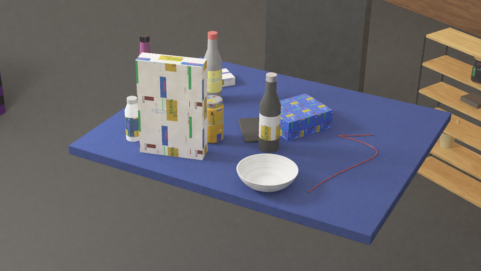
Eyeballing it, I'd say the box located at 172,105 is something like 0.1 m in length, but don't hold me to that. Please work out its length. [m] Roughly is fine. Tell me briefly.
0.3 m, roughly.
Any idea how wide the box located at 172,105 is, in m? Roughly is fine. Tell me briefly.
0.2 m, roughly.
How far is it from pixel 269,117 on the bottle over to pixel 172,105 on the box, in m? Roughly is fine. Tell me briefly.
Just about 0.3 m.
